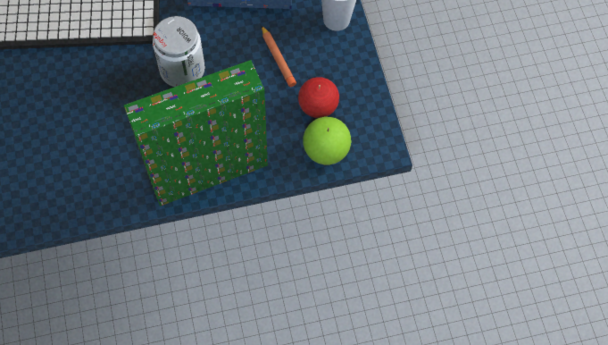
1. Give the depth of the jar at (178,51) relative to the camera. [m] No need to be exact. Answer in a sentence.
The camera is separated from the jar at (178,51) by 1.5 m.
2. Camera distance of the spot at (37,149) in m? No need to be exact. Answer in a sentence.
The camera depth at the spot at (37,149) is 1.5 m.
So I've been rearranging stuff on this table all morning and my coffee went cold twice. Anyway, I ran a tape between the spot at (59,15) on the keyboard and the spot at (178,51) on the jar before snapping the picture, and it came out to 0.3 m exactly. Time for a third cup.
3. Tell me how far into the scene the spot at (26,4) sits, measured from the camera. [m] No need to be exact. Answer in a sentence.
In camera coordinates, the spot at (26,4) has a depth of 1.7 m.
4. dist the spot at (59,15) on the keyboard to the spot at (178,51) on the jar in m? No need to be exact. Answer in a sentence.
Between the spot at (59,15) on the keyboard and the spot at (178,51) on the jar, the distance is 0.3 m.
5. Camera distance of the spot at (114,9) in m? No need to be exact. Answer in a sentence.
The depth of the spot at (114,9) is 1.7 m.
